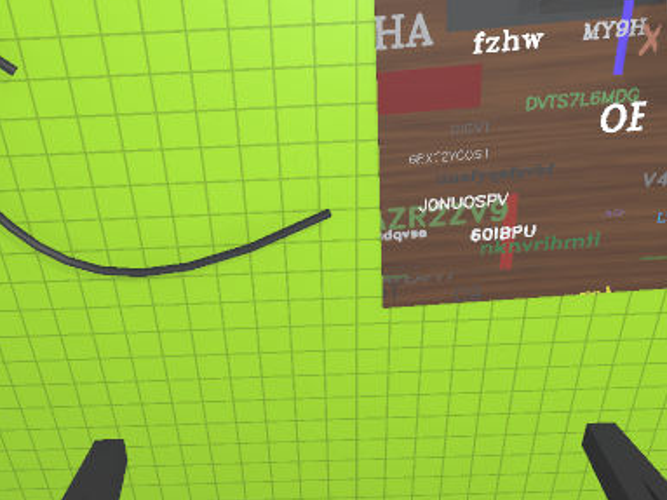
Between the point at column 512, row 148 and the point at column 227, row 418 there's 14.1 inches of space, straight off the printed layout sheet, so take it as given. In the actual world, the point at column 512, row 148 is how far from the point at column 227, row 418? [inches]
14.1 inches
